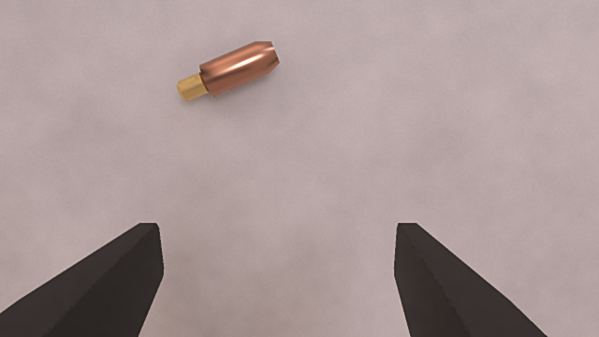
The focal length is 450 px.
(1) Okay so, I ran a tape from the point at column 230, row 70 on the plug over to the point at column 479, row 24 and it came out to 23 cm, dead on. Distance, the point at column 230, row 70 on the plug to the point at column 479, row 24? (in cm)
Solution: 23
